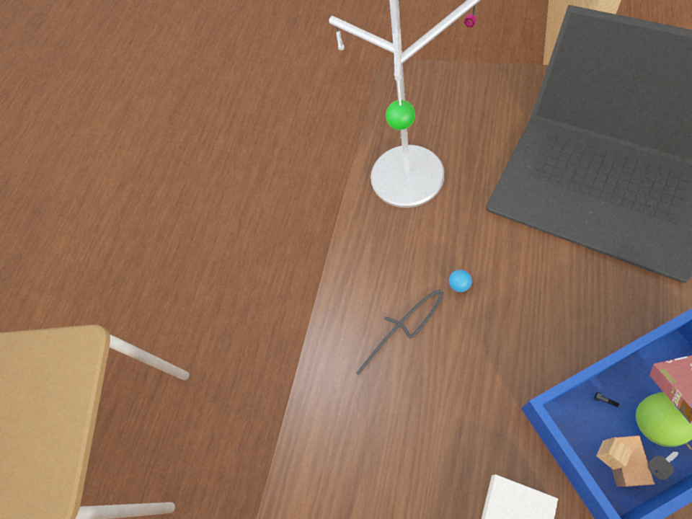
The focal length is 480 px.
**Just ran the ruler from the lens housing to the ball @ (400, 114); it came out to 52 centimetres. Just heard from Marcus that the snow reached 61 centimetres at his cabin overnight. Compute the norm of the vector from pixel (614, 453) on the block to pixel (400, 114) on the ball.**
41.9 centimetres

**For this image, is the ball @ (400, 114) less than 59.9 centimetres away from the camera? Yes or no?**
Yes

